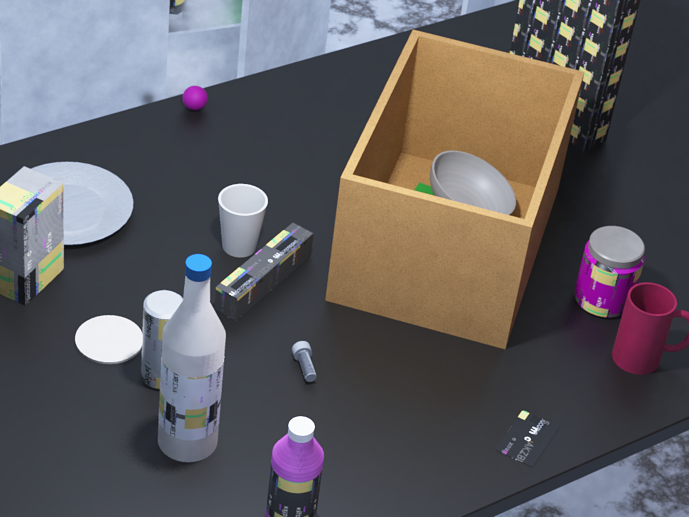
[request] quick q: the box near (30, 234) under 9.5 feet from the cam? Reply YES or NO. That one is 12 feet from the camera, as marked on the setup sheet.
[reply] NO
